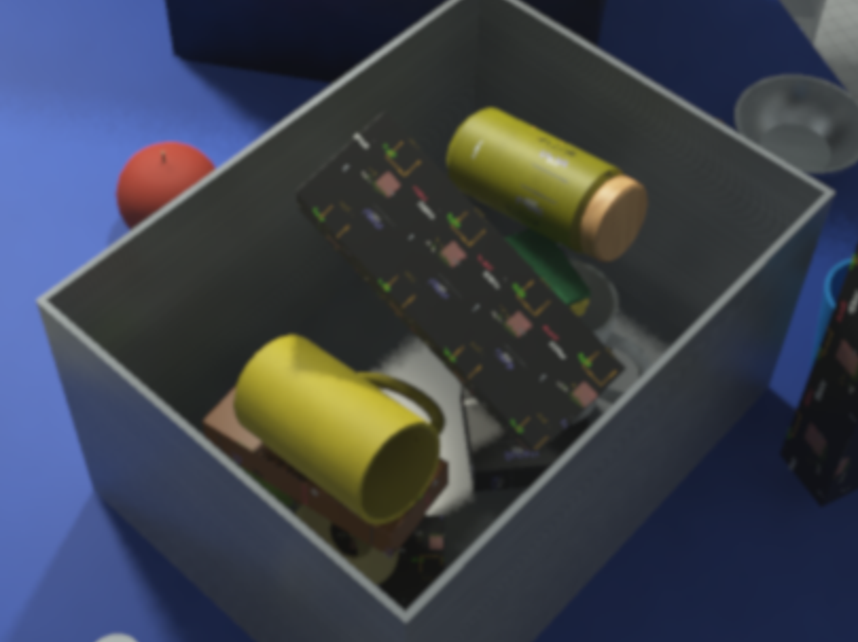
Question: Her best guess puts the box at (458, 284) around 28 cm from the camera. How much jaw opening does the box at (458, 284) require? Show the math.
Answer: Distance from the camera: about 88.5 cm
Endpoints: (411, 327), (505, 239)
Size in pixels = sqrt((505 - 411)^2 + (327 - 239)^2) = 129 px
Focal length: about 1500 px
Real size = distance from the camera * size in pixels / focal length = 88.5 * 129 / 1500 = 7.6 cm
